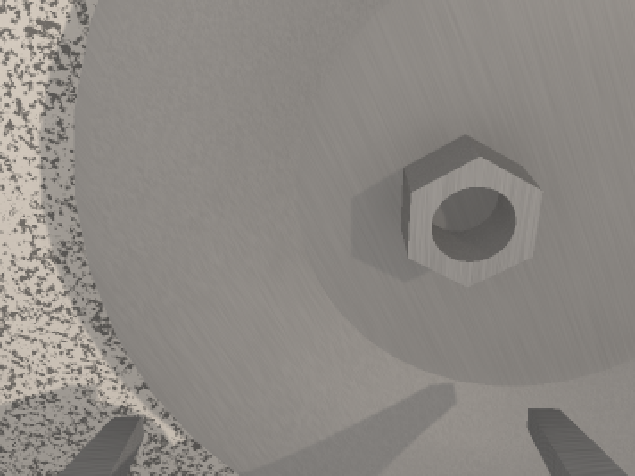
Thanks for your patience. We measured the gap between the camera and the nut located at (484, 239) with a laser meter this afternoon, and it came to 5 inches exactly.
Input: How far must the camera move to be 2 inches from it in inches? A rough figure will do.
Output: That comes to 3 inches.
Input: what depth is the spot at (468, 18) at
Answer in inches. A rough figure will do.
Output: The camera is 4 inches from the spot at (468, 18).
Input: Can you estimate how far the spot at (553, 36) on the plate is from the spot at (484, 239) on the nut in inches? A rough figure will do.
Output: Straight line: 2 inches.
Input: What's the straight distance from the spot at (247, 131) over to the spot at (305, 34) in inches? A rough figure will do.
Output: I get 1 inch.
